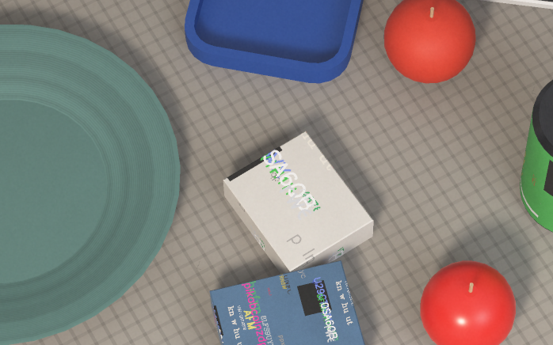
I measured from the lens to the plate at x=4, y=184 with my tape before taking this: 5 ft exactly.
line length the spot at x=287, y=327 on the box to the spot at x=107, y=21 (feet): 1
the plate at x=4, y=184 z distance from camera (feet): 5
